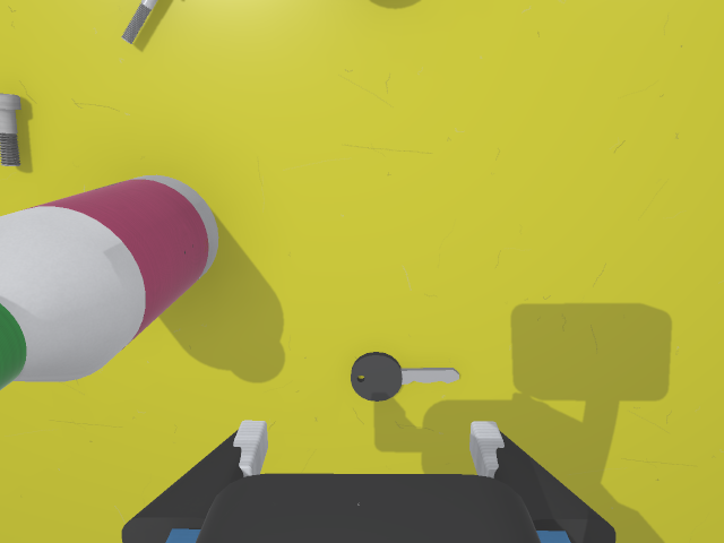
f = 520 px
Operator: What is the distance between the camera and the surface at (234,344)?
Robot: 0.273 m
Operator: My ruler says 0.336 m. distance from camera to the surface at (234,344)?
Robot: 0.336 m
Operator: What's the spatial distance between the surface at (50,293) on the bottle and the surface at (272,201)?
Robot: 0.145 m
